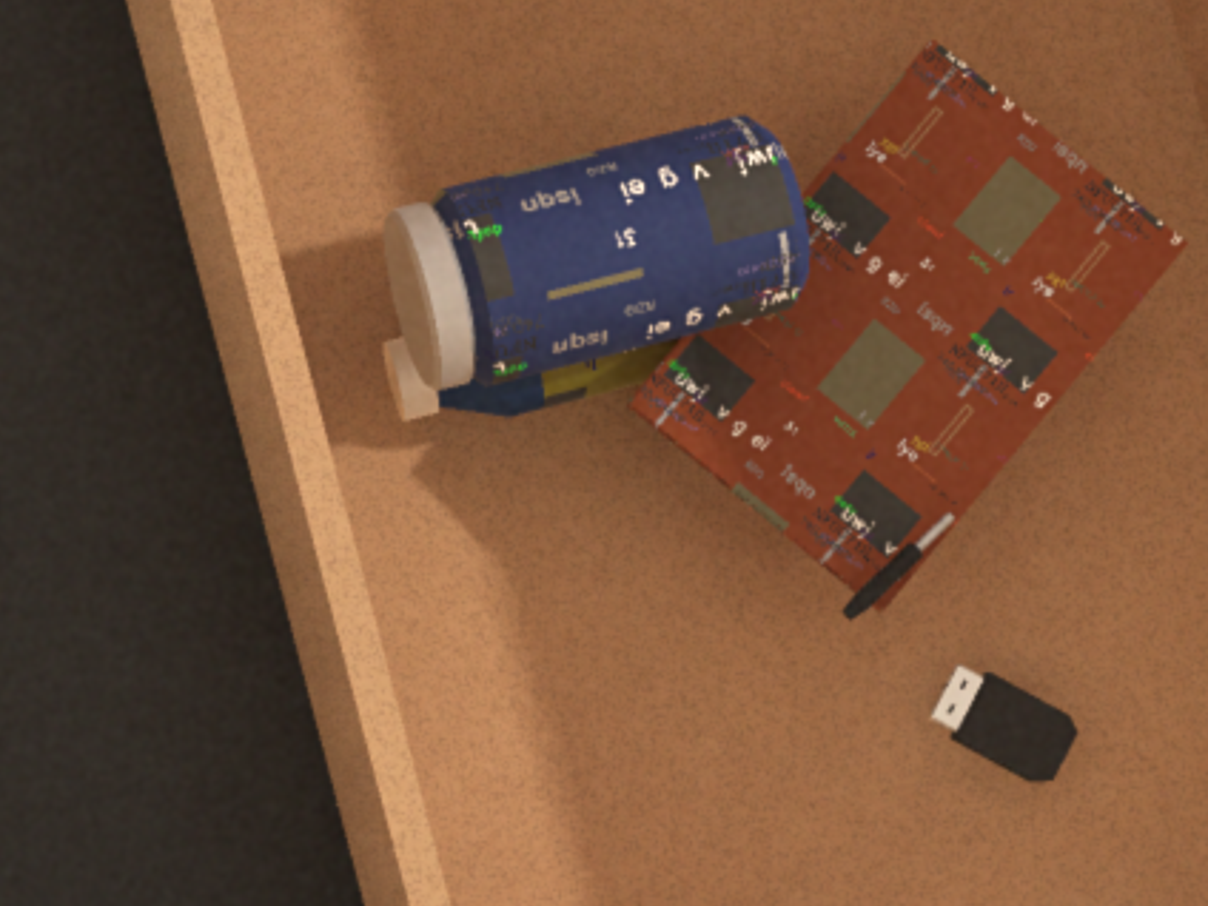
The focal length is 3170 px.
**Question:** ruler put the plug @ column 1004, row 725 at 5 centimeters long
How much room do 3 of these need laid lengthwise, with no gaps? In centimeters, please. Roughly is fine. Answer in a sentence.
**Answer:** That comes to 15 centimeters.

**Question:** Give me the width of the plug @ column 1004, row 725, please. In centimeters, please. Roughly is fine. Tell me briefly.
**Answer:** 3 centimeters wide.

